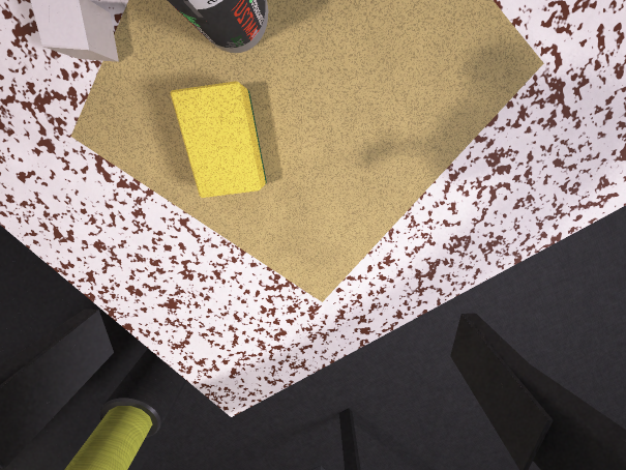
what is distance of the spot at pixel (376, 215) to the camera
304 millimeters
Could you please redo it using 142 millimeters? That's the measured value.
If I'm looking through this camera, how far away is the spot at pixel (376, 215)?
142 millimeters
